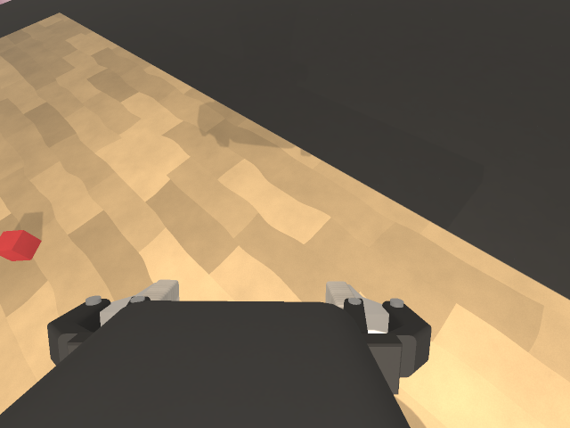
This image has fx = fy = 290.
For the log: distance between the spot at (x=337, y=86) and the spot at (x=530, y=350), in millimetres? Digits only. 1434
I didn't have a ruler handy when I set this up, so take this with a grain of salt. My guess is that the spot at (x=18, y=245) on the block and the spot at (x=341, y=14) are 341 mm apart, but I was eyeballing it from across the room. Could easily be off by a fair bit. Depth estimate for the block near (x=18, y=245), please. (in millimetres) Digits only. 288
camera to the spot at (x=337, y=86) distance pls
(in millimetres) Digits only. 1433
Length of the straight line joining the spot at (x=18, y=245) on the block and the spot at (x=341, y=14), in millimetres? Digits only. 2160
